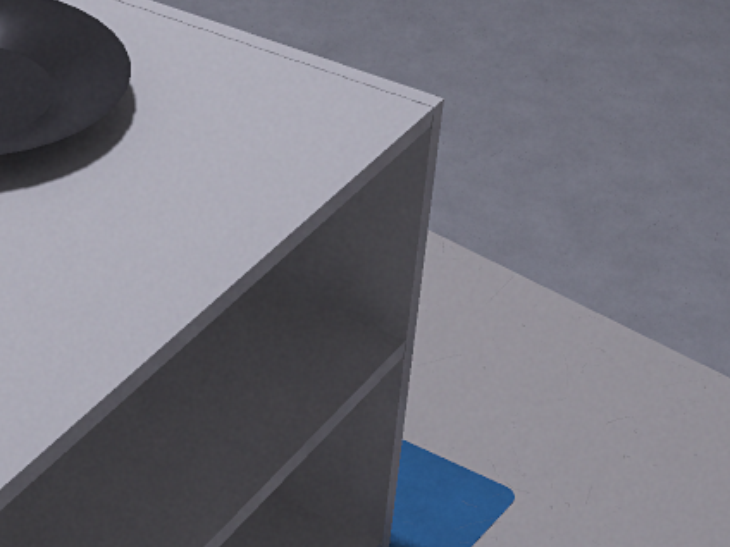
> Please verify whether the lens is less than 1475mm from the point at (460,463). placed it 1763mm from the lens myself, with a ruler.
No.
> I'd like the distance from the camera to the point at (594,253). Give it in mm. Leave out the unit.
3581
